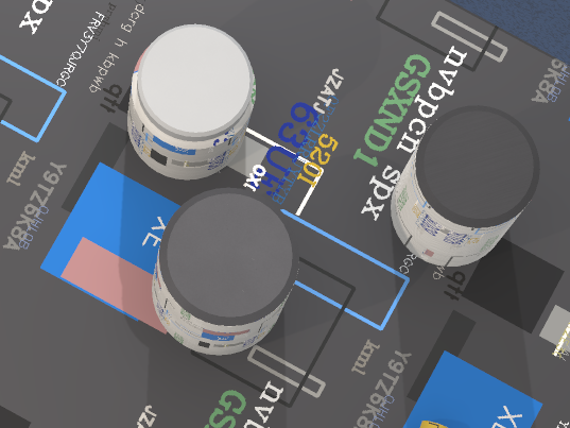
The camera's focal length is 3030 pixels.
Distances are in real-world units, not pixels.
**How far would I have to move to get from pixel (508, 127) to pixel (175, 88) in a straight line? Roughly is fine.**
0.2 m.

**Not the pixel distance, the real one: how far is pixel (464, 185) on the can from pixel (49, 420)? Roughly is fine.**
0.3 m.

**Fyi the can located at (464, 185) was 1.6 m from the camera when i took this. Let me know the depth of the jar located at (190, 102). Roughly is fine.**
1.6 m.

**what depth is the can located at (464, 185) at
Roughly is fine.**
1.6 m.

